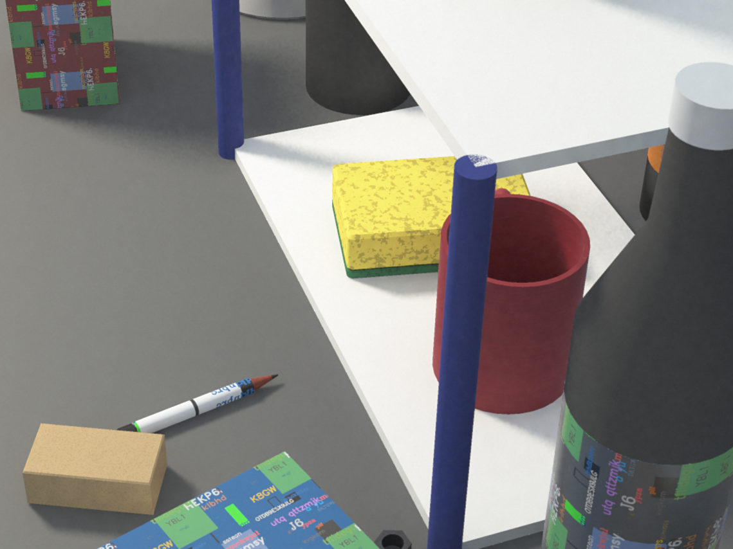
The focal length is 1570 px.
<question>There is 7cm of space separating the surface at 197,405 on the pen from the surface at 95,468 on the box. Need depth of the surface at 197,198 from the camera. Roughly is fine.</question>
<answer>89cm.</answer>
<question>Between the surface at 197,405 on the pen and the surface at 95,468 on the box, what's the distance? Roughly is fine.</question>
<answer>7cm.</answer>
